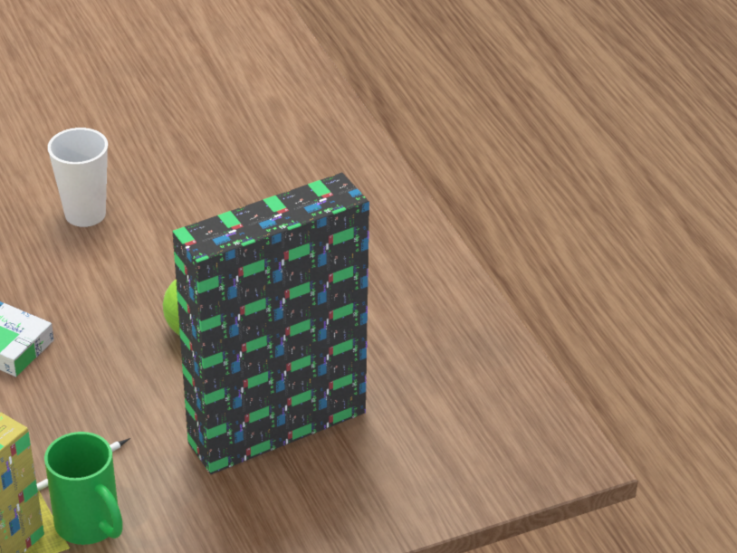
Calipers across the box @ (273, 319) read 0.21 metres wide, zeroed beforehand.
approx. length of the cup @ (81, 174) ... 0.12 metres
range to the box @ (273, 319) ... 2.02 metres
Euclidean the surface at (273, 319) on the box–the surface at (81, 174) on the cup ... 0.47 metres
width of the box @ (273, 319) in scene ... 0.21 metres
